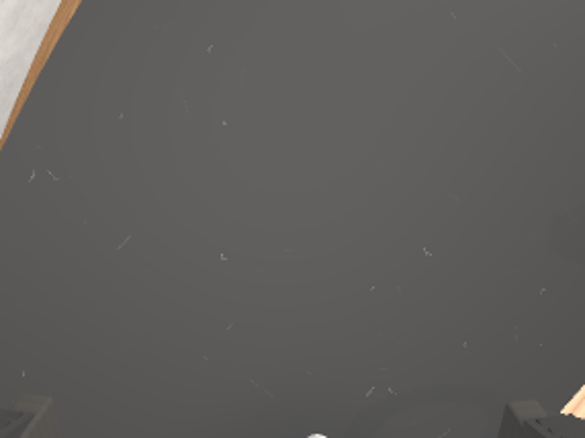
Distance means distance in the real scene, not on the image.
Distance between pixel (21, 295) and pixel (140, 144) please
Approximately 0.093 meters
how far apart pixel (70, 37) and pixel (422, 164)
Approximately 0.151 meters
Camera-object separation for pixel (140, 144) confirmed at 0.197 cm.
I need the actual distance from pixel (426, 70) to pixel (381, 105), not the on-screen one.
Approximately 0.023 meters
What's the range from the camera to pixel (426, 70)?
Approximately 0.192 meters
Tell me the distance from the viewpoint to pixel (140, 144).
Roughly 0.197 meters. The 0.197 cm figure must have the wrong number or unit.
